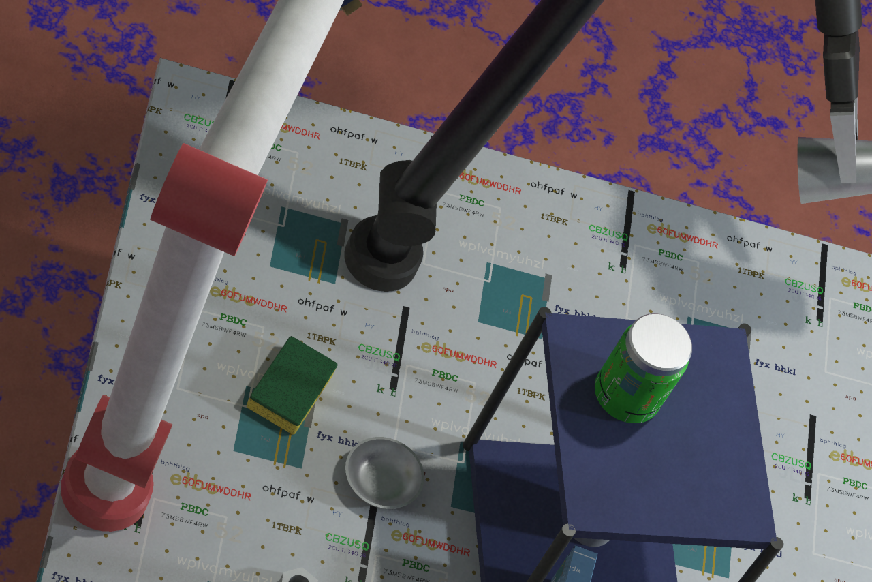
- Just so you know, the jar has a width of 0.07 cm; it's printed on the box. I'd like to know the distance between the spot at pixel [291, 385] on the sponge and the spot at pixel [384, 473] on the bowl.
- Looks like 0.14 m.
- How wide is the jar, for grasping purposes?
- I think there's been a mix-up: it looks like 0.07 m, not 0.07 cm.
